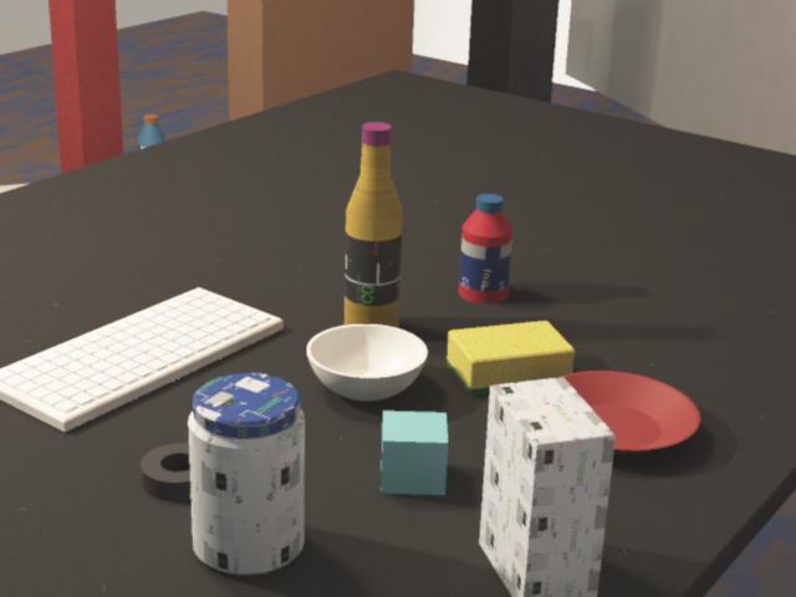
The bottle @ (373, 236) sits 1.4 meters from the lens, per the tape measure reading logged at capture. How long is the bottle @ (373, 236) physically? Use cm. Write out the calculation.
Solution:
Distance from the camera ≈ 140.0 cm (your figure)
Endpoints: (372, 323), (376, 122)
Apparent size = sqrt((376 - 372)^2 + (323 - 122)^2) = 201 px
Focal length ≈ 1330 px
True size = distance from the camera * apparent size / focal length = 140.0 * 201 / 1330 = 21.2 cm
